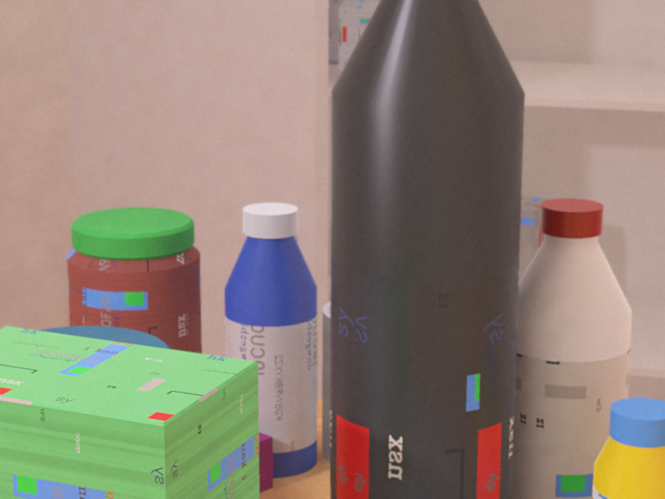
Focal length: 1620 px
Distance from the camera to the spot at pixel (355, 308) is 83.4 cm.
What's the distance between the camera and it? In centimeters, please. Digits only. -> 83.4
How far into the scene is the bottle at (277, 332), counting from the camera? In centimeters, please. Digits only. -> 99.6
